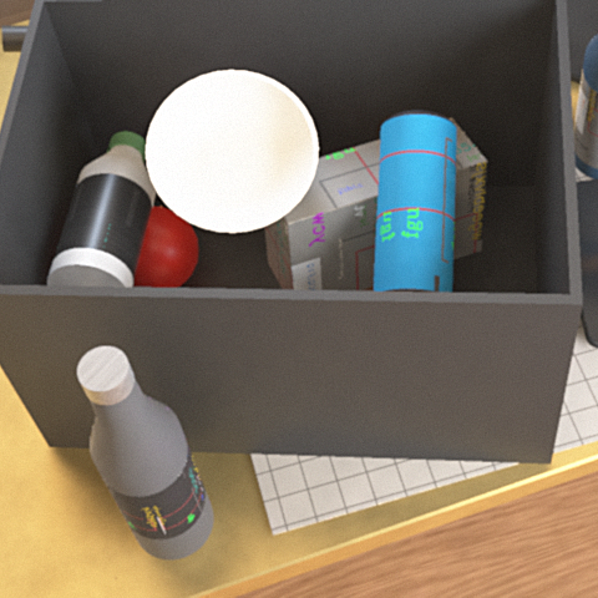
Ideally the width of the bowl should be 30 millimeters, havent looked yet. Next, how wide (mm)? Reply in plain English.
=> The span of the bowl from edge to edge is 117 millimeters.
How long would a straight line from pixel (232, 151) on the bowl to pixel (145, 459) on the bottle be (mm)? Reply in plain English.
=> A string stretched from pixel (232, 151) on the bowl to pixel (145, 459) on the bottle would measure 235 millimeters.
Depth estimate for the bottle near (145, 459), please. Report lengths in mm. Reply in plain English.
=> In camera coordinates, the bottle near (145, 459) has a depth of 756 millimeters.
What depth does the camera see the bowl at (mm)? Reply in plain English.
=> The camera is separated from the bowl by 862 millimeters.
